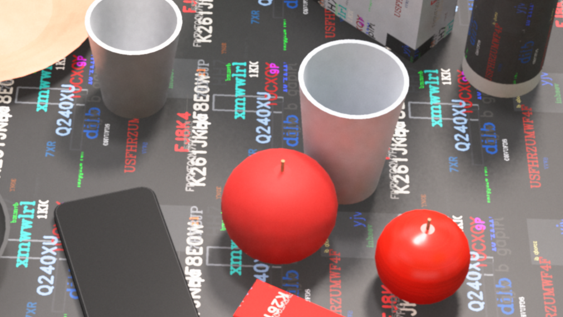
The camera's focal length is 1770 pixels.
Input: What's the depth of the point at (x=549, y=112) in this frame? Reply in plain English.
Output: The range from the camera to the point at (x=549, y=112) is 4.5 ft.
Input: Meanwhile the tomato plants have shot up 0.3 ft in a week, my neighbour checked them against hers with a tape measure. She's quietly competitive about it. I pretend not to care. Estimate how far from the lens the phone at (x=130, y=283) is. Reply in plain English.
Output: The phone at (x=130, y=283) has a depth from the camera of 4.1 ft.
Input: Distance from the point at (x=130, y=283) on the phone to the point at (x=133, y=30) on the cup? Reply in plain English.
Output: From the point at (x=133, y=30) on the cup to the point at (x=130, y=283) on the phone it is 0.7 ft.
